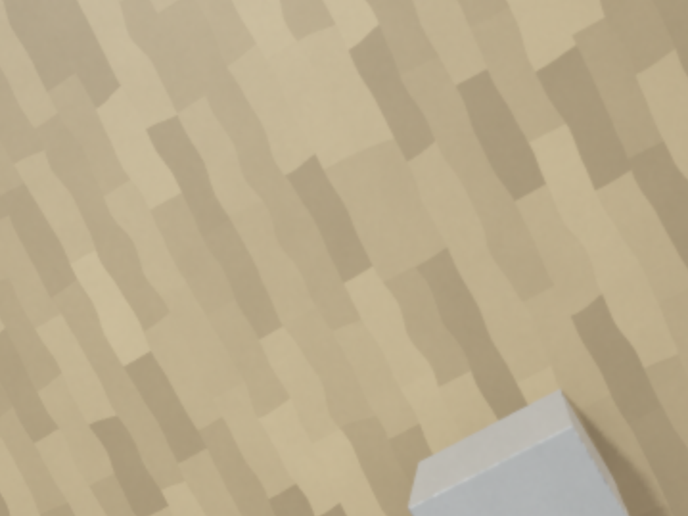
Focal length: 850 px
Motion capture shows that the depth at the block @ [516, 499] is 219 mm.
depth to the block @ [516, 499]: 219 mm
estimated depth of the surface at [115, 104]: 268 mm
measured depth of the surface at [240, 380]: 270 mm
